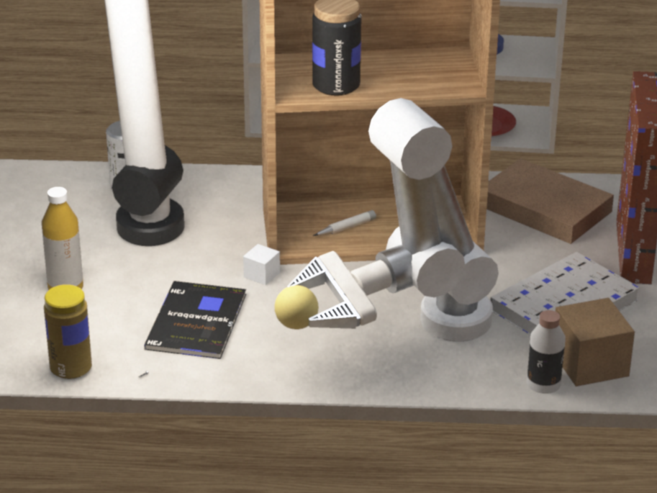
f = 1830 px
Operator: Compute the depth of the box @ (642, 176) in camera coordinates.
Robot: roughly 292 centimeters
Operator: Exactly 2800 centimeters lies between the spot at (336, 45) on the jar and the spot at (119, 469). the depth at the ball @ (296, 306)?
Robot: roughly 272 centimeters
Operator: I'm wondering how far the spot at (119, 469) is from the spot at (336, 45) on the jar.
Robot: I think there's been a mix-up: it looks like 133 centimeters, not 2800 centimeters.
